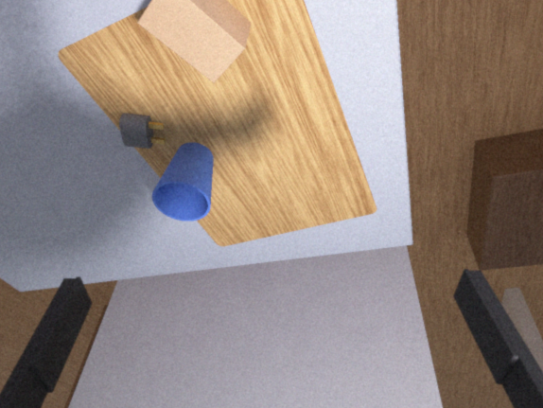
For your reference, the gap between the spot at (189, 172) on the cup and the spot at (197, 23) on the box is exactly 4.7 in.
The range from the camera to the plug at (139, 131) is 12.5 in.
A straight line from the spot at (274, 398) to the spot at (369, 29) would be 19.4 in long.
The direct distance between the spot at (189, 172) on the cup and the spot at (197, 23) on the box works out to 4.7 in.
